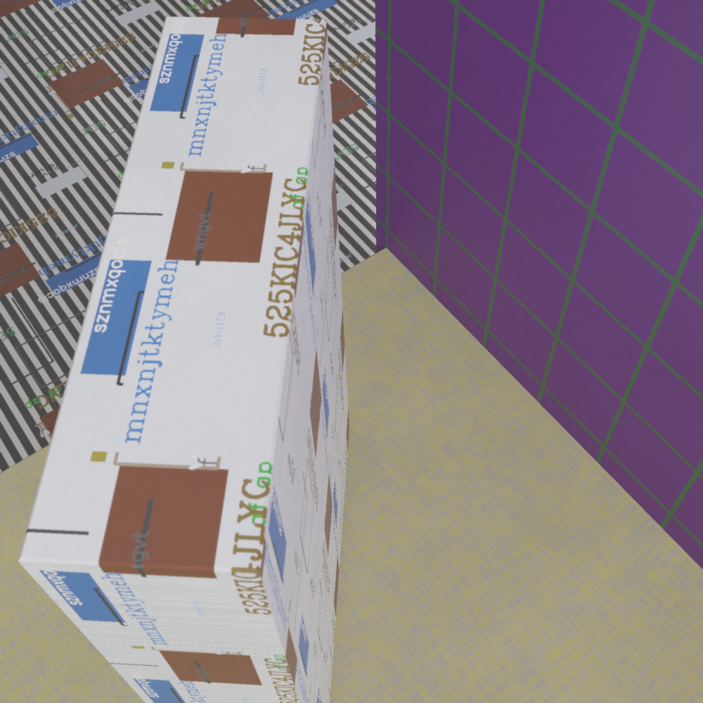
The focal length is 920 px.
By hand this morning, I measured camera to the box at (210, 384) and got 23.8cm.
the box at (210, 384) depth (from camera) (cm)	23.8
